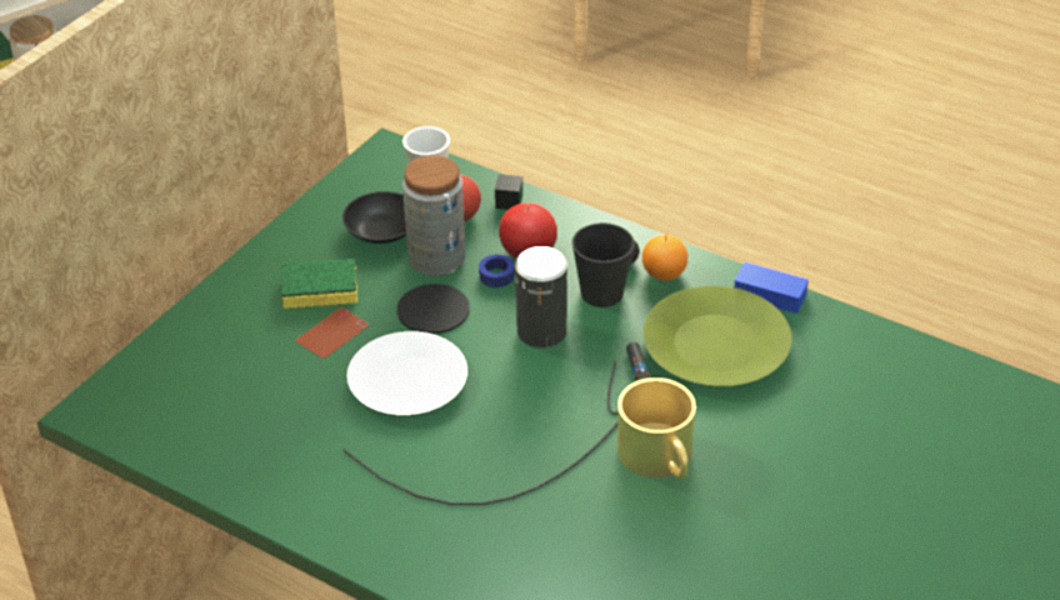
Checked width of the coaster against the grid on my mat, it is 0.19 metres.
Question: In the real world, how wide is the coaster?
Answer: 0.19 metres

